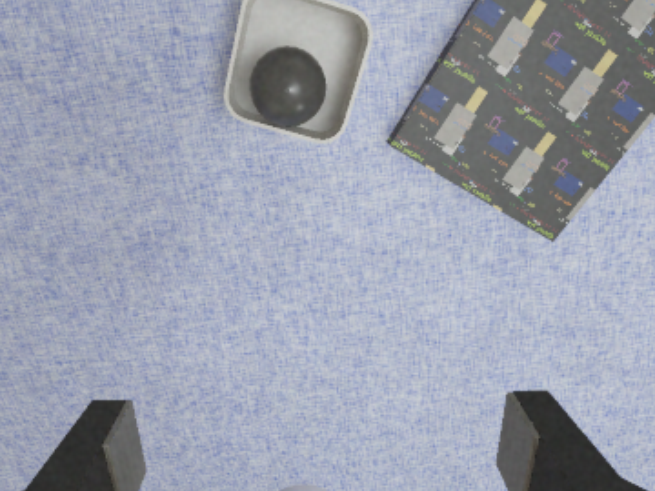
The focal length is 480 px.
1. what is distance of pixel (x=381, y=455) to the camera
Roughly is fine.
21 in
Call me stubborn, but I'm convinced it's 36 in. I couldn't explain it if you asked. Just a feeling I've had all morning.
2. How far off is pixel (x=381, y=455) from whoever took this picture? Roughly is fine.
21 in
